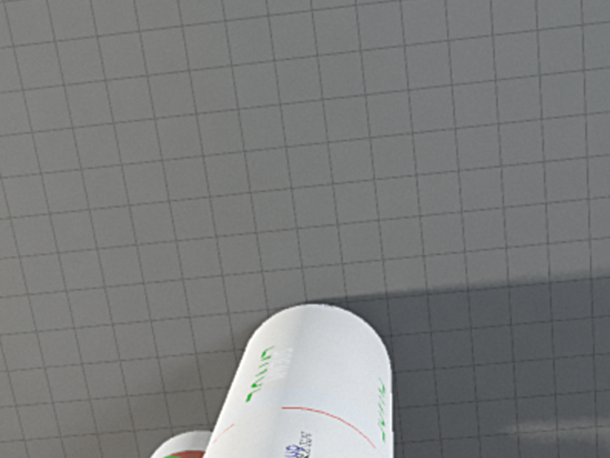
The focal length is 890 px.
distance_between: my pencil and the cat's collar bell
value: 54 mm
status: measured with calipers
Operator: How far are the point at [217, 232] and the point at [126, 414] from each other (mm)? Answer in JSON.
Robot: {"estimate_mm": 79}
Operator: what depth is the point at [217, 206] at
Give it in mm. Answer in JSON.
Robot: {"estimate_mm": 308}
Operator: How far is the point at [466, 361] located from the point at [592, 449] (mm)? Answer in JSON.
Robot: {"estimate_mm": 58}
